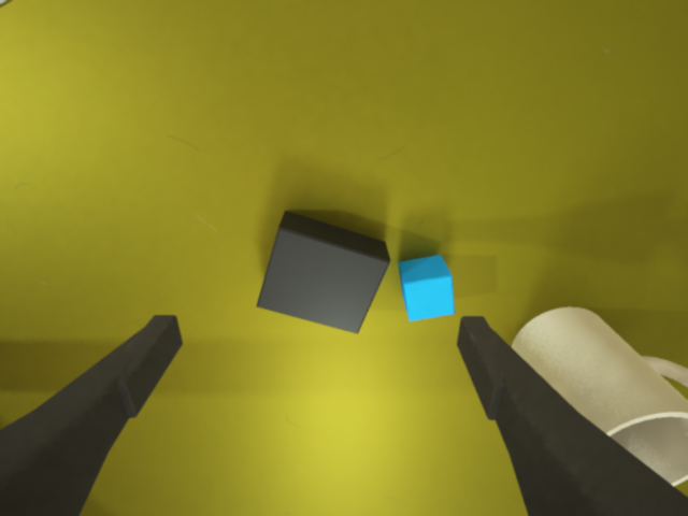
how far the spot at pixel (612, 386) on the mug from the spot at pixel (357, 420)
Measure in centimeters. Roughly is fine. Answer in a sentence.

Going straight from the spot at pixel (612, 386) on the mug to the spot at pixel (357, 420) covers 18 cm.

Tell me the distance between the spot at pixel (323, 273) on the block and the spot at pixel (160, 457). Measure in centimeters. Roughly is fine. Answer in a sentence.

As the crow flies, the spot at pixel (323, 273) on the block to the spot at pixel (160, 457) is 24 cm.

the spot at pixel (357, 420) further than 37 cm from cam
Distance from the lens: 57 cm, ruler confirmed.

Yes.

